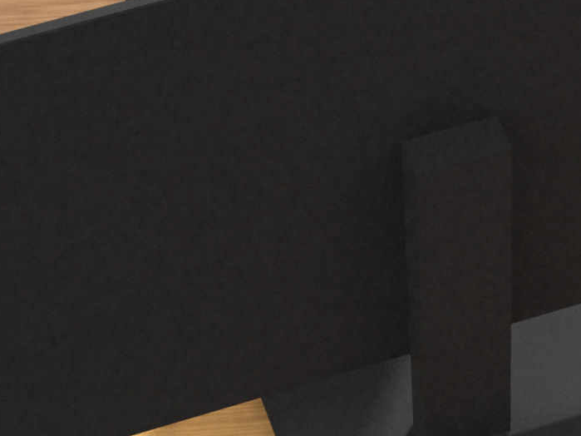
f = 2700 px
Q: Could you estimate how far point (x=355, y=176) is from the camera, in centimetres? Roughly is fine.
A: 148 cm.
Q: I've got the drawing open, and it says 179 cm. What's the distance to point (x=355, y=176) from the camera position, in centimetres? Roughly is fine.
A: 179 cm.
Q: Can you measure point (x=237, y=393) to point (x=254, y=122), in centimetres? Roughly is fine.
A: 29 cm.
